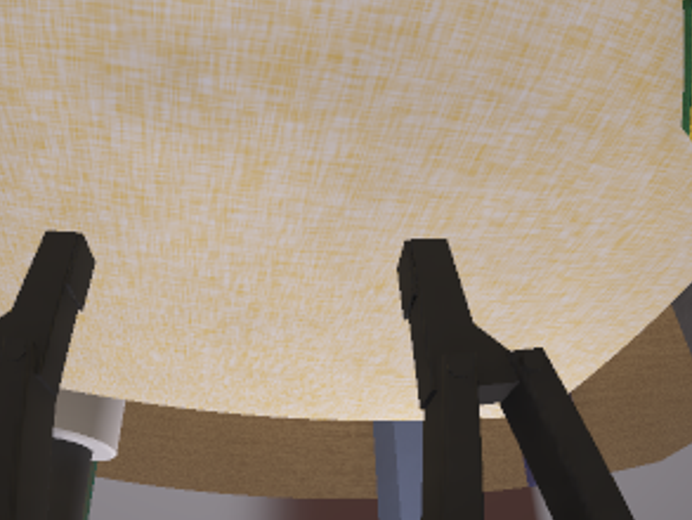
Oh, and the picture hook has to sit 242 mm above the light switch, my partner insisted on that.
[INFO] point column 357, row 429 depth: 2772 mm
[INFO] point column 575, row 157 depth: 209 mm
